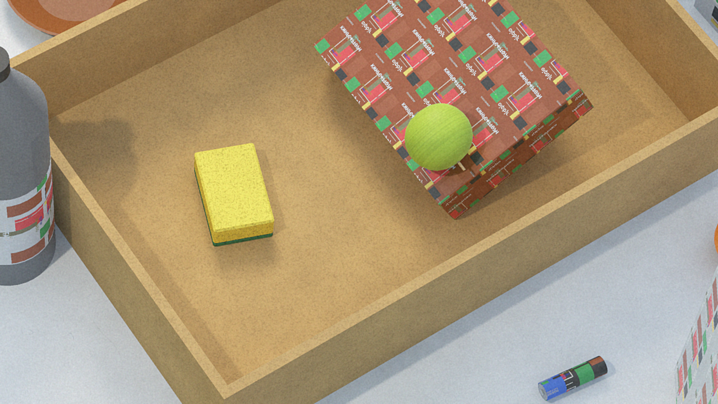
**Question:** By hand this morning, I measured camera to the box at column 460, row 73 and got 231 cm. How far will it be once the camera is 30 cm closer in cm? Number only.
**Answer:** 201

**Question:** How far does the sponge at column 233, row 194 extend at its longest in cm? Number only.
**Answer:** 9

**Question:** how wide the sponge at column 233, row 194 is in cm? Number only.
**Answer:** 6

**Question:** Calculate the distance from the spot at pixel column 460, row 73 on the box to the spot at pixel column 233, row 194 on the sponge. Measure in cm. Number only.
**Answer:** 24

